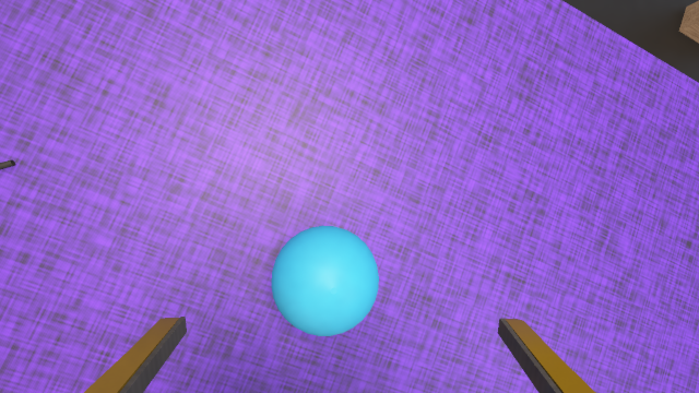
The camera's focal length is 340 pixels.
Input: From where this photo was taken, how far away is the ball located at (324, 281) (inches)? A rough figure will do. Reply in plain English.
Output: Around 7 inches.
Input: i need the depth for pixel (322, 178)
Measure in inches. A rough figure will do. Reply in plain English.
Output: The depth is 10 inches.
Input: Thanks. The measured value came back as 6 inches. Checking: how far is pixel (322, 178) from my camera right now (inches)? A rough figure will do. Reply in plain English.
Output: The camera is 6 inches from pixel (322, 178).
